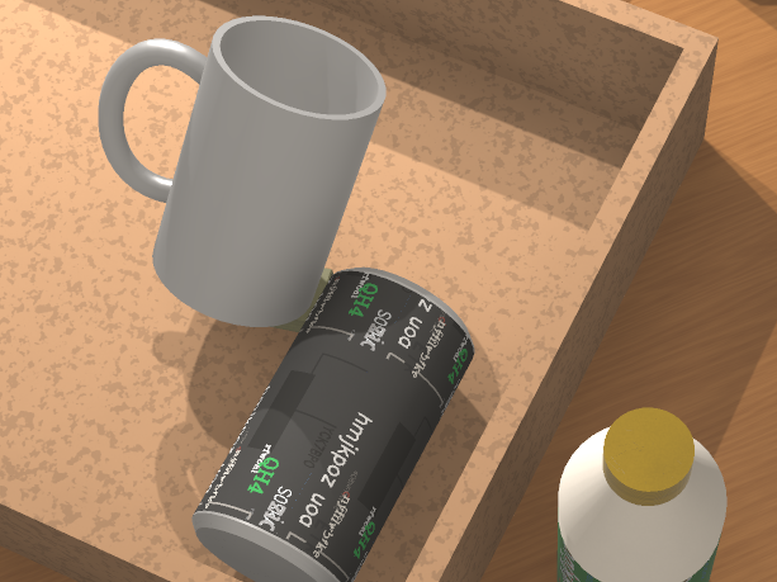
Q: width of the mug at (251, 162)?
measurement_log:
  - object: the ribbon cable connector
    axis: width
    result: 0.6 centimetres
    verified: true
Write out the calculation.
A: Depth ≈ 68.7 cm
Opposite edges: (98, 113), (346, 202)
Span in the image = √((346 - 98)² + (202 - 113)²) = 263 px
Focal length ≈ 1770 px
Real span = depth × span in the image / focal length = 68.7 × 263 / 1770 = 10.2 cm
